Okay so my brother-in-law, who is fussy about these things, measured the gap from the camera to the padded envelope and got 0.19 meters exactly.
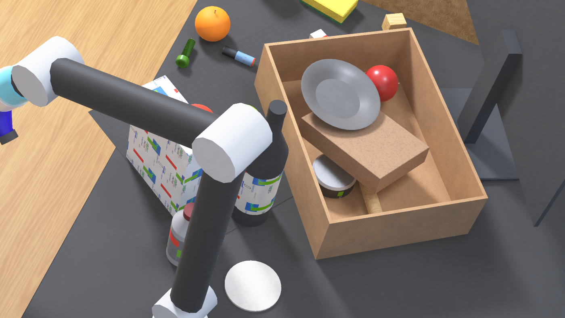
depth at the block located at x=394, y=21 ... 2.43 meters
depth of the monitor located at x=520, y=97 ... 2.12 meters
